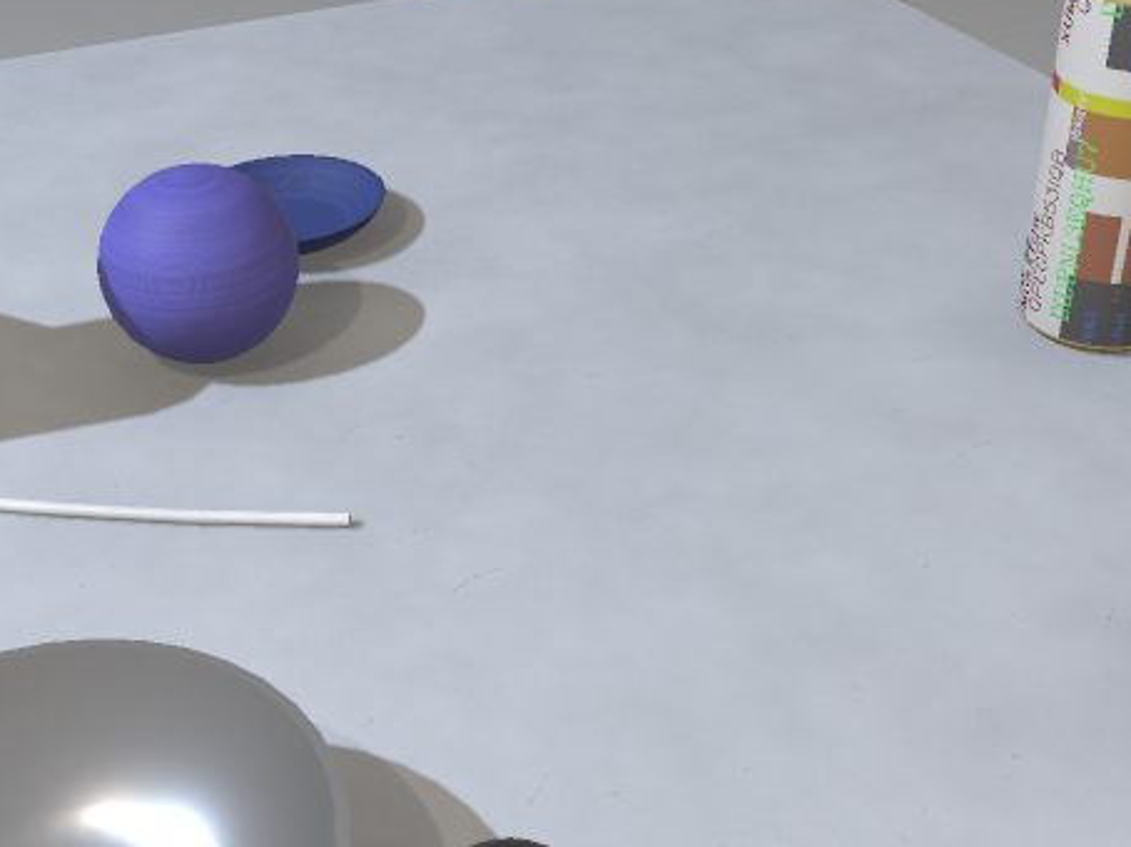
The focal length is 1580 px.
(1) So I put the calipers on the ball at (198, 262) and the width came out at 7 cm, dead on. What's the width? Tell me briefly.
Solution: The true width of the ball at (198, 262) is 7 cm.
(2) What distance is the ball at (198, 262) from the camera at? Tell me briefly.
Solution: The depth of the ball at (198, 262) is 54.3 cm.
